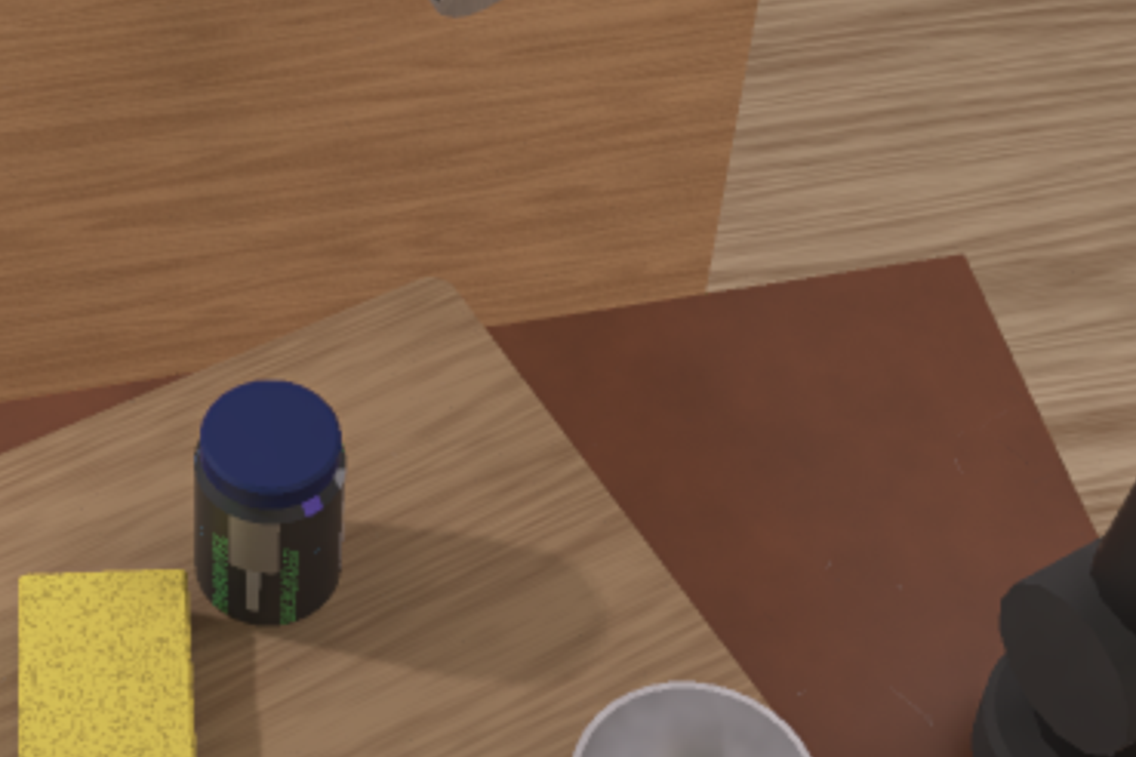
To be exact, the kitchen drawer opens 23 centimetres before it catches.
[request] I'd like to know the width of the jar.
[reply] The width of the jar is 6 centimetres.
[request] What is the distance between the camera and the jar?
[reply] The jar sits 127 centimetres from the camera.
